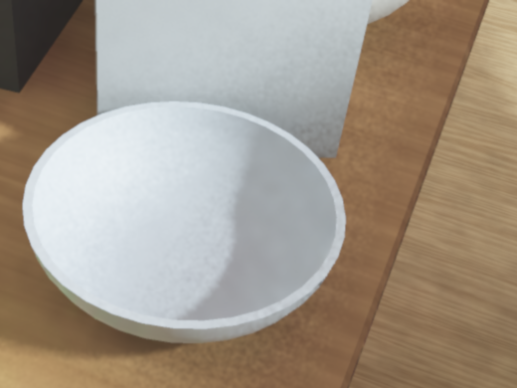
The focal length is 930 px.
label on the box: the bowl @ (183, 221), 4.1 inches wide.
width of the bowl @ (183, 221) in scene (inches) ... 4.1
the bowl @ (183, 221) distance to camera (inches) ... 13.4
